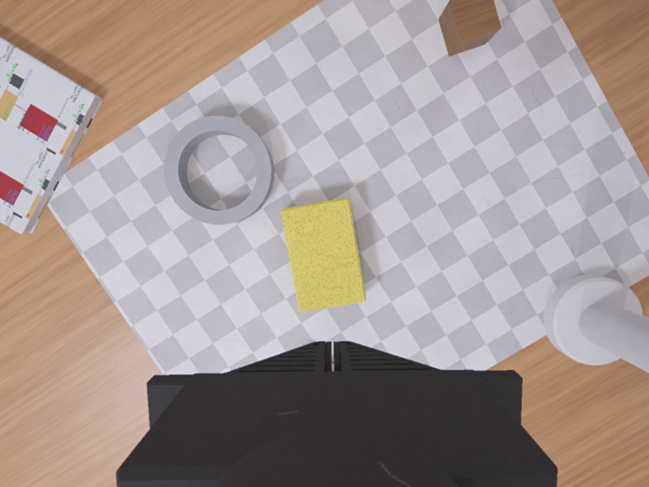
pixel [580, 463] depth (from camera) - 43.2cm.
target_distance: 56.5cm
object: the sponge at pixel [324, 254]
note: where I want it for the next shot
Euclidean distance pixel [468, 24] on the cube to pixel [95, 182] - 38.9cm.
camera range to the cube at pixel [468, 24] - 35.4cm.
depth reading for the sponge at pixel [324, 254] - 38.2cm.
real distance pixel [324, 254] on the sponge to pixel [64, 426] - 34.4cm.
